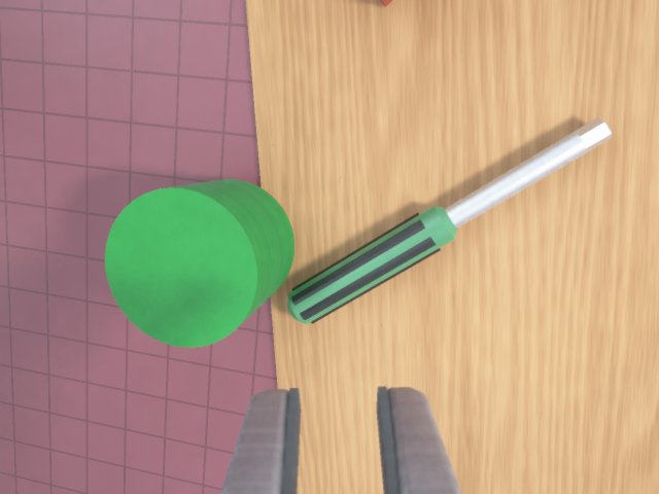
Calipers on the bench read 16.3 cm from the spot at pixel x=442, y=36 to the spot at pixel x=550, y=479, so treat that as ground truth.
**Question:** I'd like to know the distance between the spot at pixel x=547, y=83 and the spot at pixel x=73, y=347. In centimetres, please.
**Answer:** 21.2 centimetres.

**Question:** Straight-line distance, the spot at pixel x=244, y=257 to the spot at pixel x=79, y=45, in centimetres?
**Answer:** 11.5 centimetres.

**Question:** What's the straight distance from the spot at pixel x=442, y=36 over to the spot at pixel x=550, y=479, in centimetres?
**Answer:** 16.3 centimetres.

